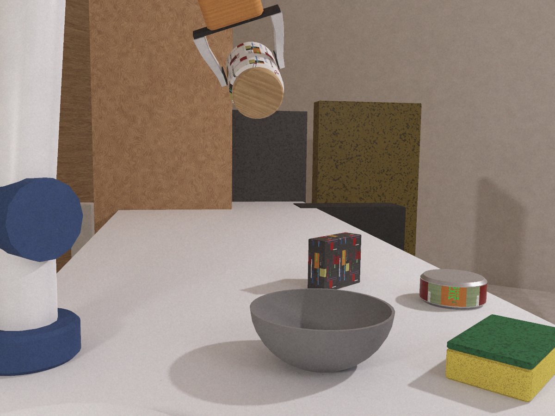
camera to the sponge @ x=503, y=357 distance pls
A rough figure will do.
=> 0.45 metres
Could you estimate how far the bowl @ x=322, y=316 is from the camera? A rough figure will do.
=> 0.58 metres
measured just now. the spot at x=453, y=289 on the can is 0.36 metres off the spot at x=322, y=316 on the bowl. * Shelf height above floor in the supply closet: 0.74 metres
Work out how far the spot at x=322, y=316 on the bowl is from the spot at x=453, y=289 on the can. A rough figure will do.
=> 0.36 metres
